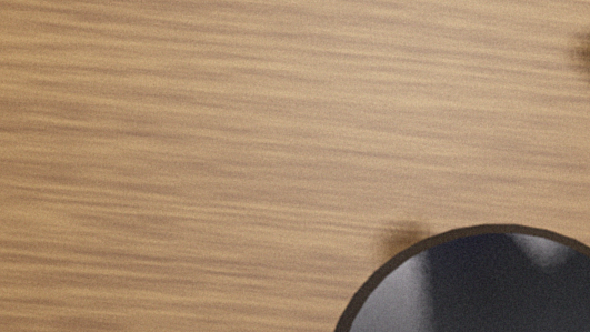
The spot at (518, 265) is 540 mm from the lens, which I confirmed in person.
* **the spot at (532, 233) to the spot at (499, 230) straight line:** 7 mm
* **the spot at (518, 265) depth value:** 540 mm
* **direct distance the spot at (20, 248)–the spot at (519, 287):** 120 mm
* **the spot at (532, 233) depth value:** 544 mm
